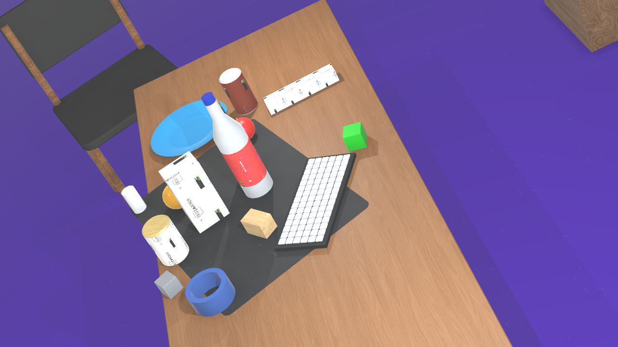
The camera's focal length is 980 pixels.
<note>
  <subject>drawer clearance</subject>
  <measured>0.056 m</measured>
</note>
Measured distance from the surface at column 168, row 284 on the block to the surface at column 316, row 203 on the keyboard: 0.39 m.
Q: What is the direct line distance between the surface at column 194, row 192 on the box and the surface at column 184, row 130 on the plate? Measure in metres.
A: 0.47 m
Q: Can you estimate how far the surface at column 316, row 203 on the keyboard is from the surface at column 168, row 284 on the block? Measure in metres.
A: 0.39 m
